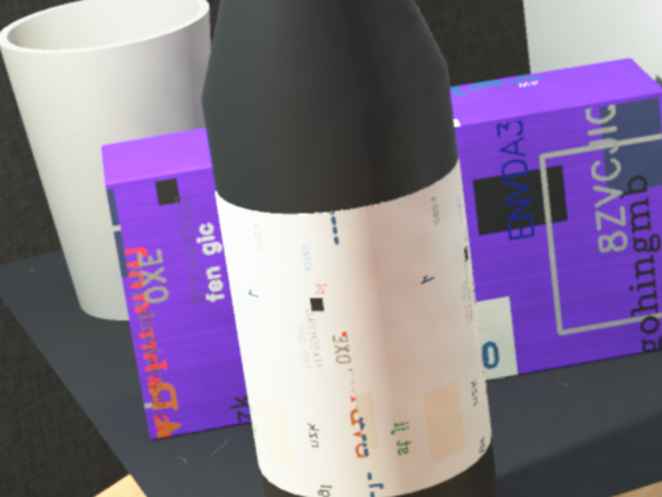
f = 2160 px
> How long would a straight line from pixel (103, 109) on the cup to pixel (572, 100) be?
16.8 cm.
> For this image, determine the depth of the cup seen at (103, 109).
73 cm.
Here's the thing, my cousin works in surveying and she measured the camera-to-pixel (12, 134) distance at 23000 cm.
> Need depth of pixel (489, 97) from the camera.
66.9 cm.
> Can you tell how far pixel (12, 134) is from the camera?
About 100.9 cm, going by the photo. Is 23000 cm a typo?
